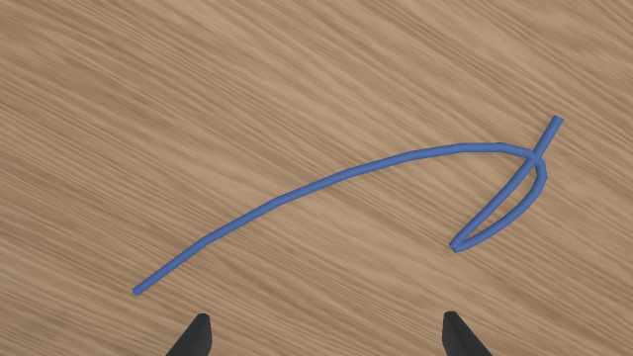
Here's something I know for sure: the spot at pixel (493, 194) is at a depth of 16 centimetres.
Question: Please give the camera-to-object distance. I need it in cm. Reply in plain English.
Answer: 16 centimetres, as you mentioned.

